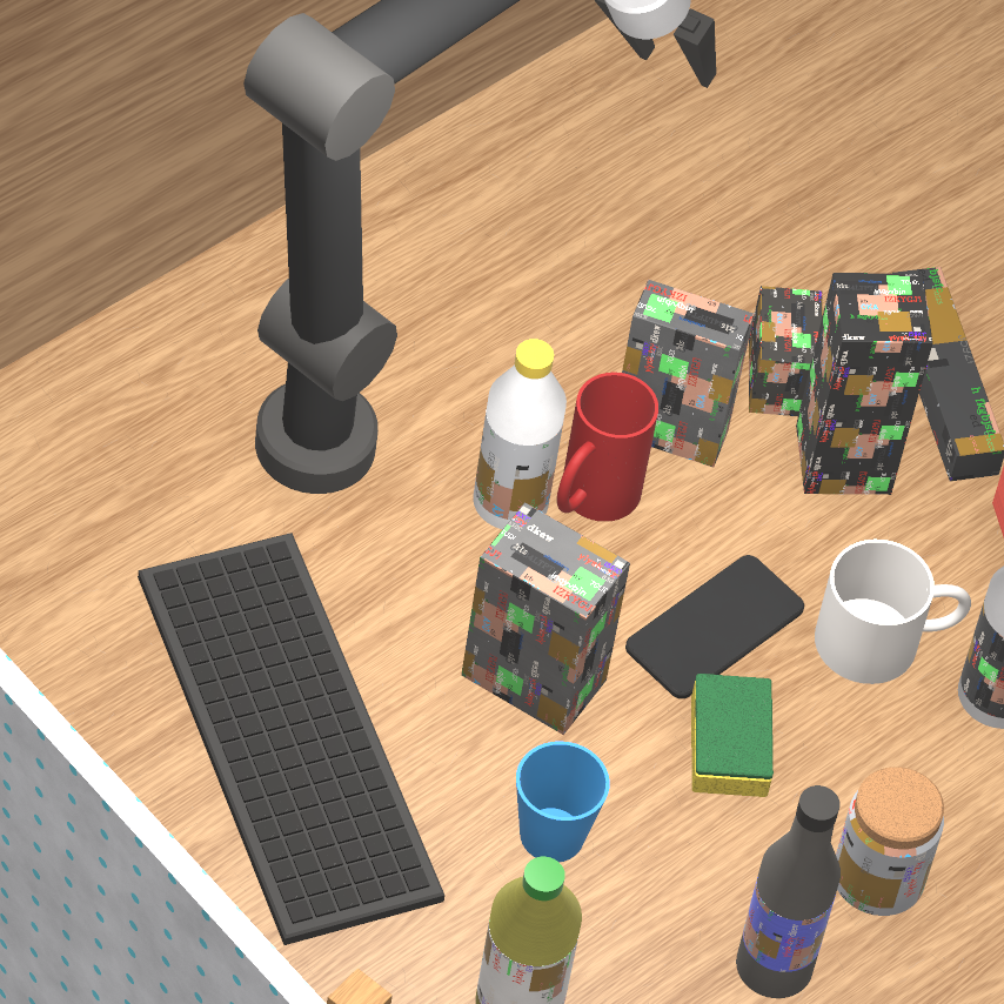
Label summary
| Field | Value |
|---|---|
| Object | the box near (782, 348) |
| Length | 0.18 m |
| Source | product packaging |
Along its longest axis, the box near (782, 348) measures 0.18 m.
